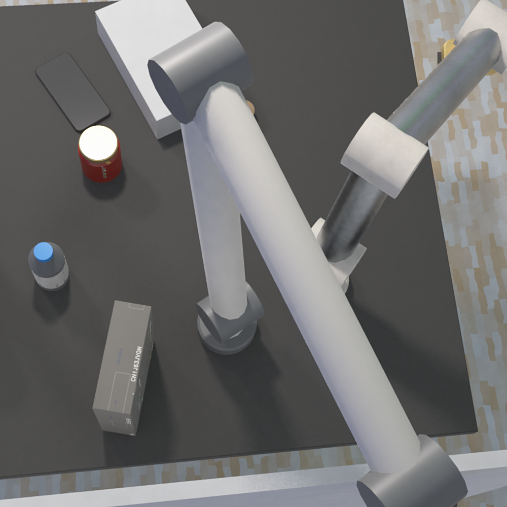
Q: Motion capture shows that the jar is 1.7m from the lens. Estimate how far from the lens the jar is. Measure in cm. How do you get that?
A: Depth ≈ 170.0 cm (your figure)
Answer: 170.0 cm
